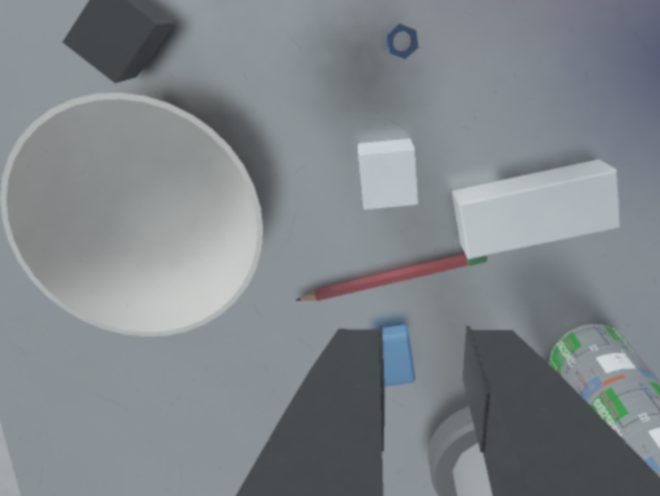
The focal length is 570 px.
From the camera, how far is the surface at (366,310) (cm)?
37.1 cm
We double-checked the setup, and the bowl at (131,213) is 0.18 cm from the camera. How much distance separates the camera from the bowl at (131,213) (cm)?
Roughly 34.7 cm. The 0.18 cm figure must have the wrong number or unit.
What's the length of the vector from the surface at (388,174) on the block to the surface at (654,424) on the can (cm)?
18.5 cm
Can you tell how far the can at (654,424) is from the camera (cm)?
27.7 cm
